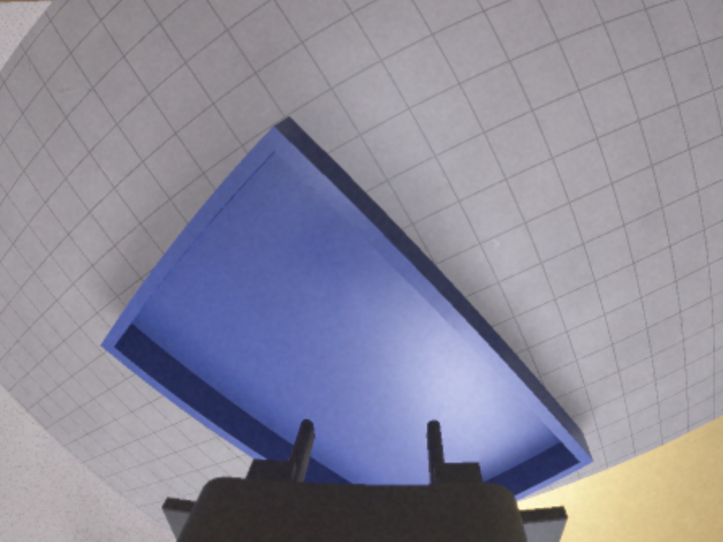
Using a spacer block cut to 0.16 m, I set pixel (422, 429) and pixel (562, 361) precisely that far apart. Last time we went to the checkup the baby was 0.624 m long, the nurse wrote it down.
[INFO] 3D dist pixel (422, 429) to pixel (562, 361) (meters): 0.16
